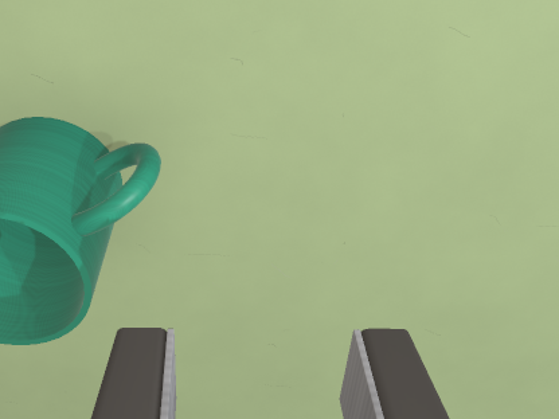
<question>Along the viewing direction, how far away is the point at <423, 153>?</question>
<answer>302 mm</answer>
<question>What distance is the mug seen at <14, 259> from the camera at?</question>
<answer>294 mm</answer>
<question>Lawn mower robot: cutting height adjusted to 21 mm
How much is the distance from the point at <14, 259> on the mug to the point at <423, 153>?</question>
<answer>212 mm</answer>
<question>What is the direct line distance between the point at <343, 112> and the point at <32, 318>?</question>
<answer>173 mm</answer>
